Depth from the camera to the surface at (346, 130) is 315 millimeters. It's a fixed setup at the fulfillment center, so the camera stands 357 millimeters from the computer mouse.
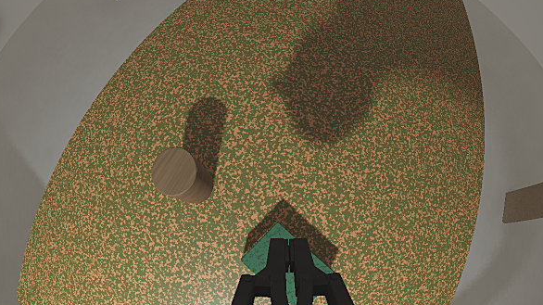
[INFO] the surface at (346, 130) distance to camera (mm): 315
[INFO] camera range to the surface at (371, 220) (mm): 277
